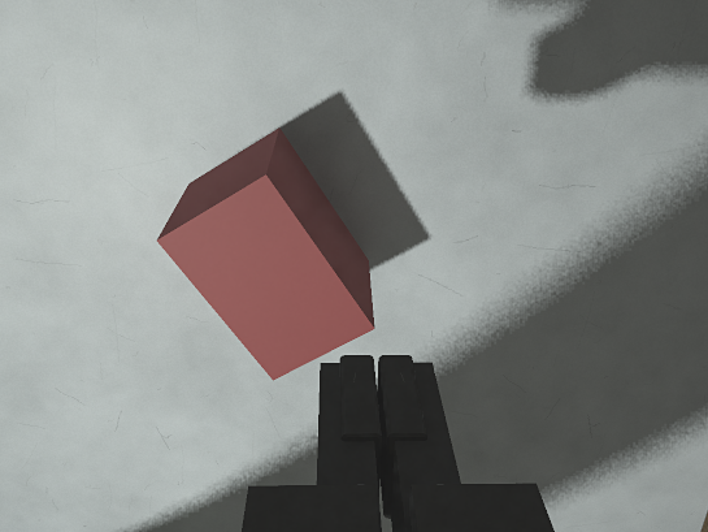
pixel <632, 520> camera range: 40 centimetres
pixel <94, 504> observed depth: 39 centimetres
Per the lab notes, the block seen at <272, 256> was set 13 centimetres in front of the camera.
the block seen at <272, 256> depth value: 13 centimetres
